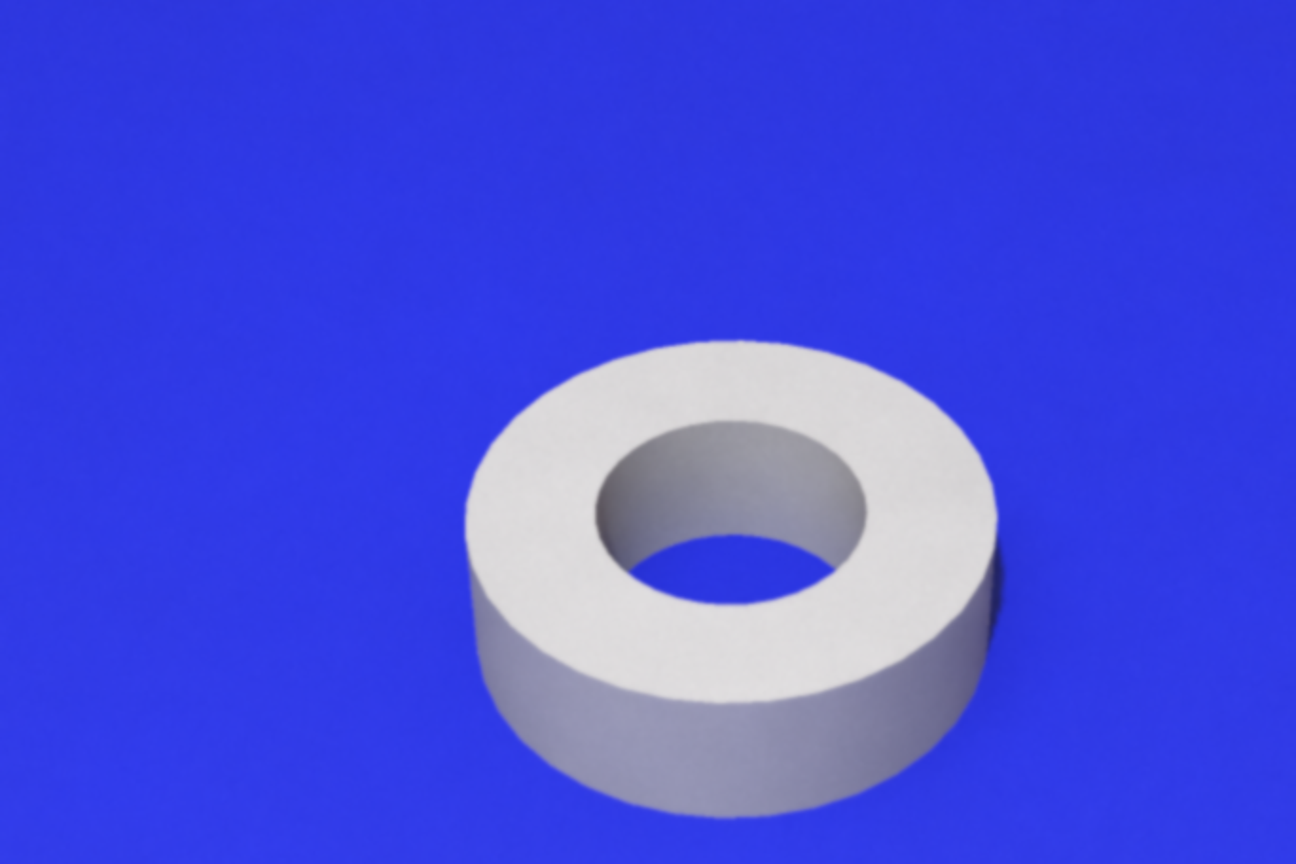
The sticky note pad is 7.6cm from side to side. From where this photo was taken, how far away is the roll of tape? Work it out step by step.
Actual size ≈ 6.0 cm
Edge pixels: (470, 579), (991, 579)
Size in the image = 991 - 470 = 521 px
Focal length ≈ 2840 px
Distance = focal length · actual size / size in the image = 2840 · 6.0 / 521 = 32.7 cm
